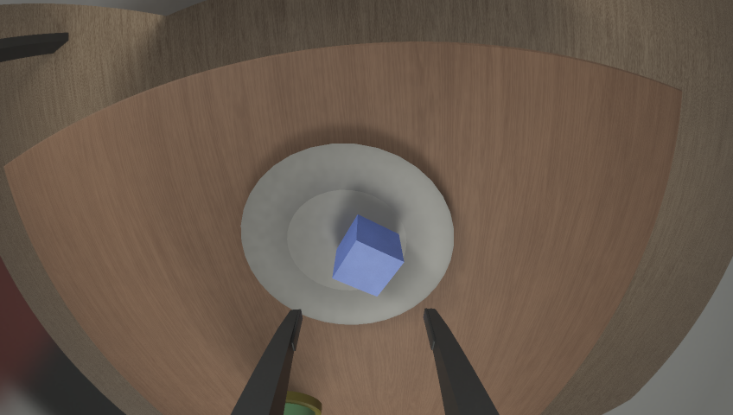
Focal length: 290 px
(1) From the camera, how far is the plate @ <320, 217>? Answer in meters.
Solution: roughly 0.245 m
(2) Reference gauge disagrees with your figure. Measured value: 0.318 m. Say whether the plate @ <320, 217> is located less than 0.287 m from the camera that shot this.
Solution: no
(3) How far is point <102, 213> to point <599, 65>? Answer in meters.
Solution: roughly 0.738 m
